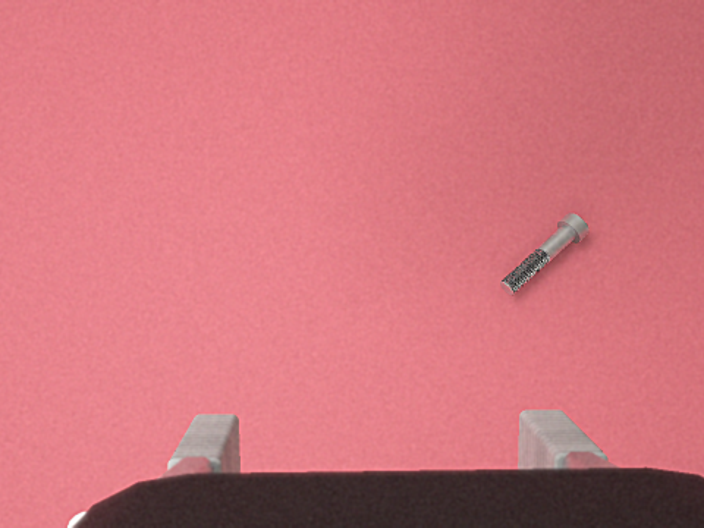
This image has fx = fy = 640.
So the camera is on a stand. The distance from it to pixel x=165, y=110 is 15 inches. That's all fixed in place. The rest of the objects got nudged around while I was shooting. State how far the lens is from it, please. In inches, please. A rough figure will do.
15 inches

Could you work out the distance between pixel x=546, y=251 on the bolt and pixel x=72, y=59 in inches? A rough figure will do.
12 inches

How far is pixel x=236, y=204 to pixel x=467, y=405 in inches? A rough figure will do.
6 inches

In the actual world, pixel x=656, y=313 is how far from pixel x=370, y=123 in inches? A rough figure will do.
7 inches

